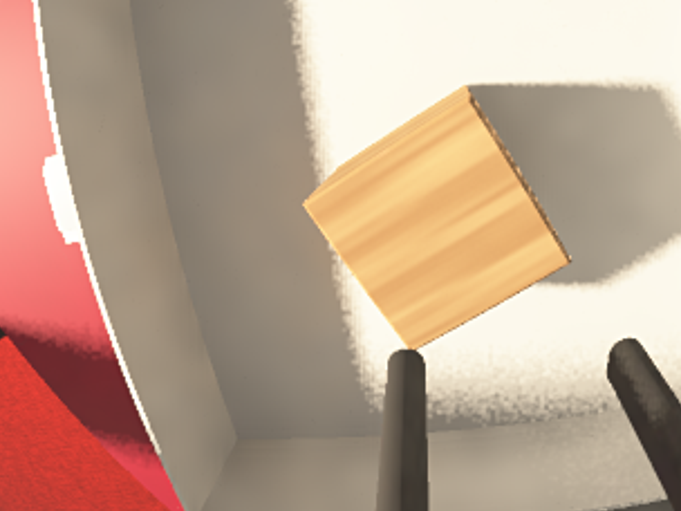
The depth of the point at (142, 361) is 202 millimetres.
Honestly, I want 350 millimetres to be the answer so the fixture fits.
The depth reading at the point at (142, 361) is 202 millimetres.
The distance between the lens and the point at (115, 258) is 193 millimetres.
